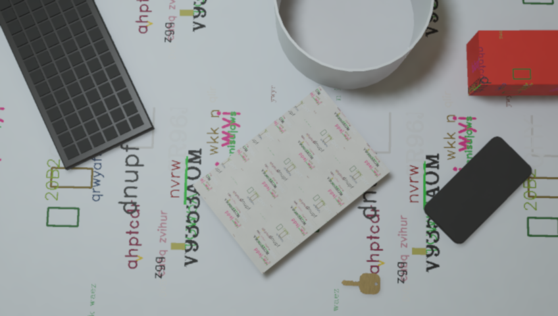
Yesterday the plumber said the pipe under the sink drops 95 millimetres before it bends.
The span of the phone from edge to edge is 70 millimetres.
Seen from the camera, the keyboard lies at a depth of 1061 millimetres.
